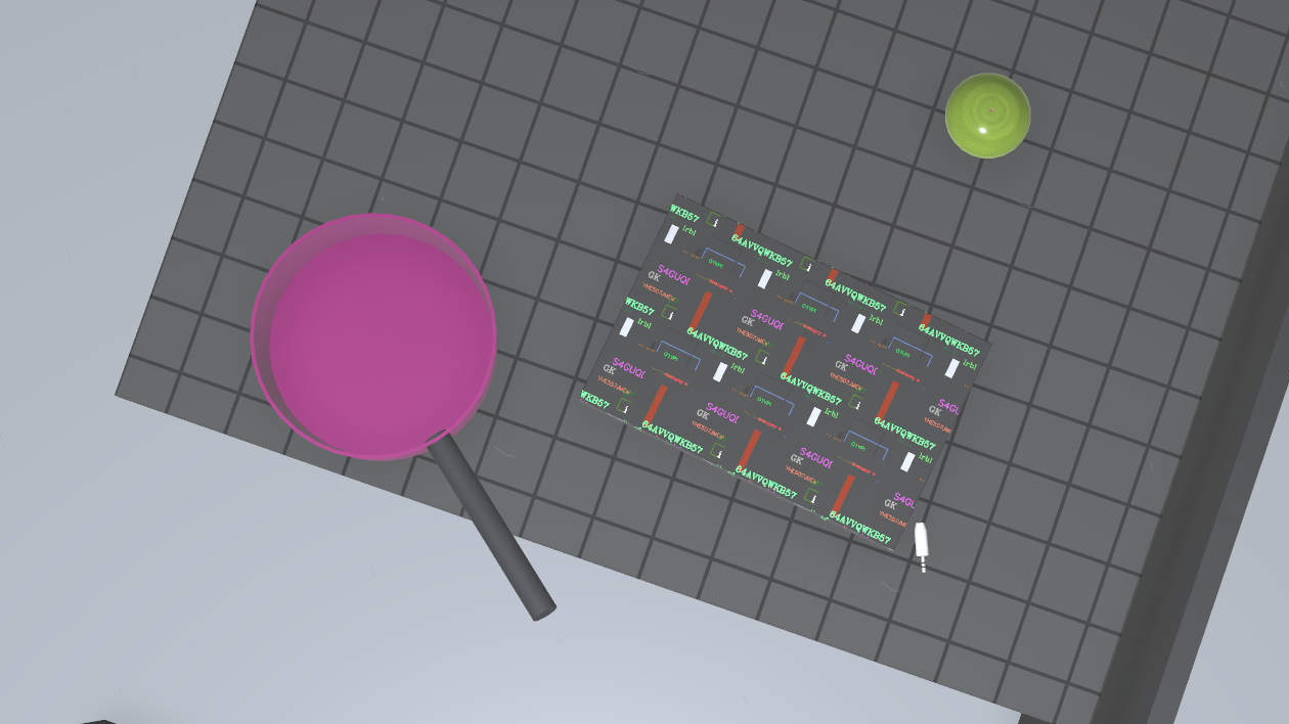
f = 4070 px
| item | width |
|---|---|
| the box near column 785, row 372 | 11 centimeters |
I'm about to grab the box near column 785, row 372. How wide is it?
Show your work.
Physical span ≈ 11.0 cm (as stated)
No estimate is needed, so the answer is 11.0 cm.
